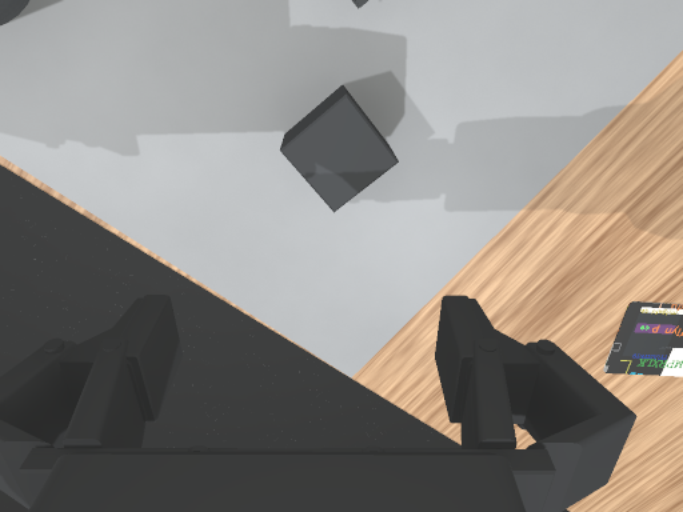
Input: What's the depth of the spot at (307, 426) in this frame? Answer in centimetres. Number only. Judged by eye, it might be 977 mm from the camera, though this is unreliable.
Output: 129.5
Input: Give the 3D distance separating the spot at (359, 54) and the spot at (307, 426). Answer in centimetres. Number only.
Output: 119.8
